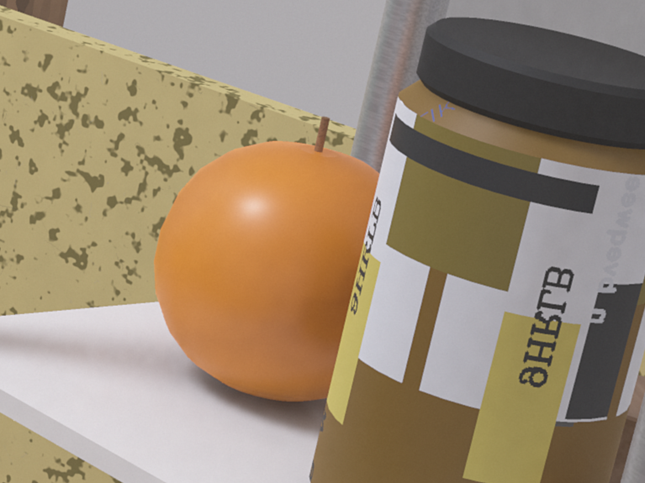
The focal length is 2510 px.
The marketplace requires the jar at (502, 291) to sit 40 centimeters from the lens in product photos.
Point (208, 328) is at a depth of 70.9 centimeters.
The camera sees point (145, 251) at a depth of 116.8 centimeters.
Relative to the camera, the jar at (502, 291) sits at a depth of 61.1 centimeters.
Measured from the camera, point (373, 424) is 63.1 centimeters away.
